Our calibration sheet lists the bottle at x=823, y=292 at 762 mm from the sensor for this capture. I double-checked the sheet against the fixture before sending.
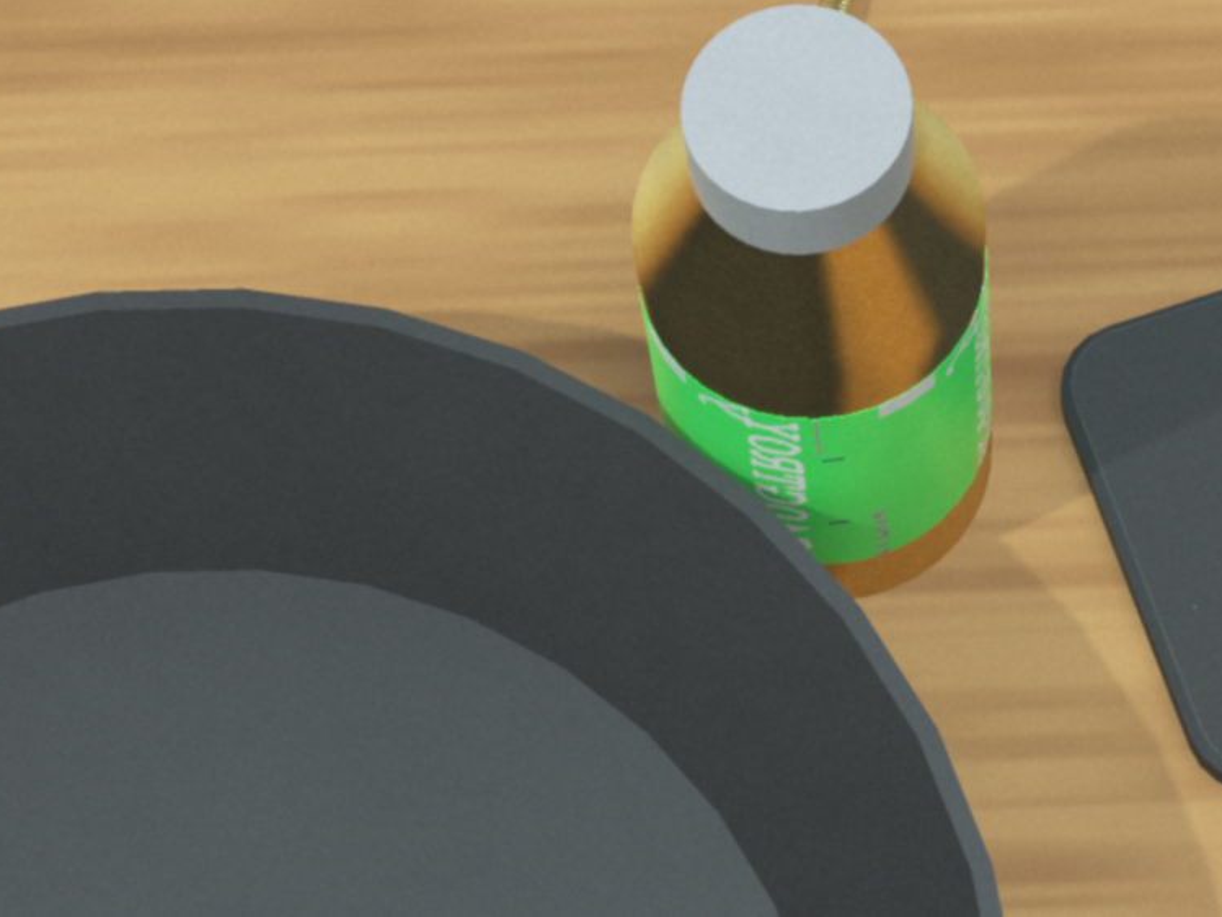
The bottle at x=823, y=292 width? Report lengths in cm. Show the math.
Depth ≈ 76.2 cm (your figure)
Endpoints: (643, 310), (987, 293)
Size in pixels = √((987 − 643)² + (310 − 293)²) = 344 px
Focal length ≈ 4940 px
Actual size = depth × size in pixels ÷ focal length = 76.2 × 344 ÷ 4940 = 5.3 cm
